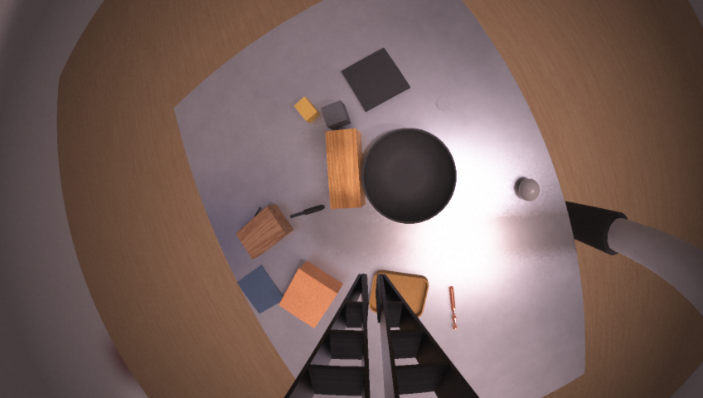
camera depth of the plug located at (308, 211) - 46.3 centimetres
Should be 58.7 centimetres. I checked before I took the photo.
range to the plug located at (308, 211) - 58.7 centimetres
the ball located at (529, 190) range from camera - 45.4 centimetres
